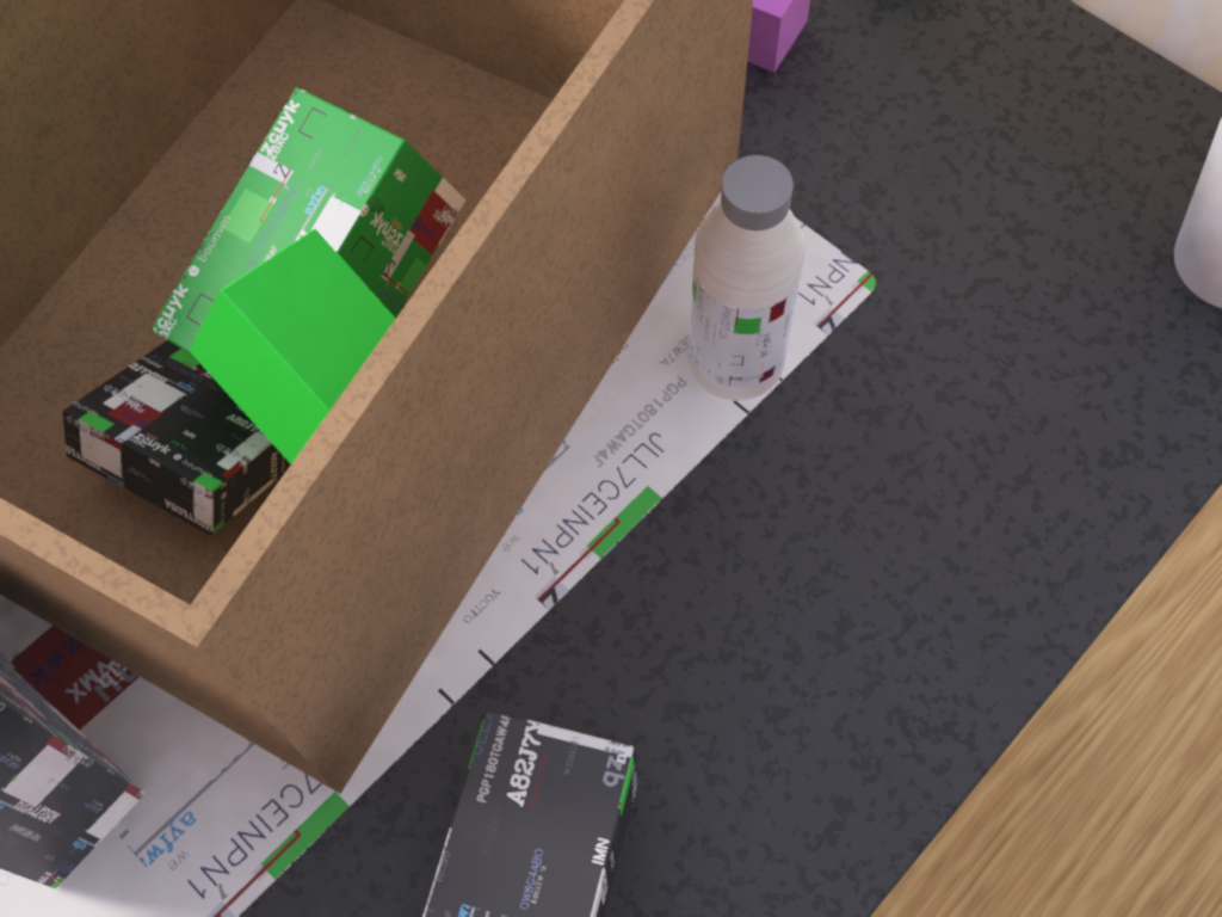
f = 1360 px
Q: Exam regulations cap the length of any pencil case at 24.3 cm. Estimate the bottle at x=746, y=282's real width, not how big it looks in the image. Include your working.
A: Distance from the camera: about 61.9 cm
Endpoints: (693, 274), (799, 281)
Size in the image = sqrt((799 - 693)^2 + (281 - 274)^2) = 106 px
True size = distance from the camera * size in the image / focal length = 61.9 * 106 / 1360 = 4.8 cm
